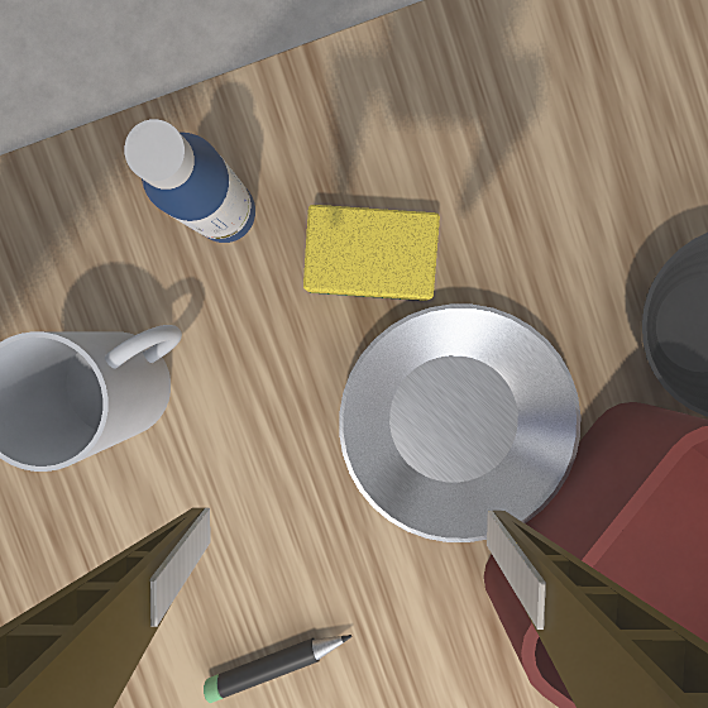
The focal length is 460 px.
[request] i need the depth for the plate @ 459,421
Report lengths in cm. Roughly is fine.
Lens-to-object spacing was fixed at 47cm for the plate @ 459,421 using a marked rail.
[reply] 47cm
